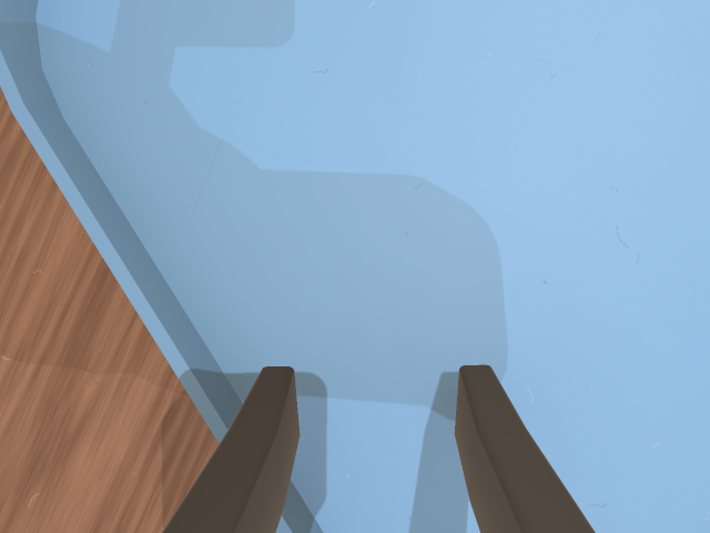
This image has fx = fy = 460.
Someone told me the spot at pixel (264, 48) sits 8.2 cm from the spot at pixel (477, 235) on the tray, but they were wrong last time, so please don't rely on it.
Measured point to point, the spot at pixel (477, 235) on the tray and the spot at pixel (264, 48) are 7.1 cm apart.
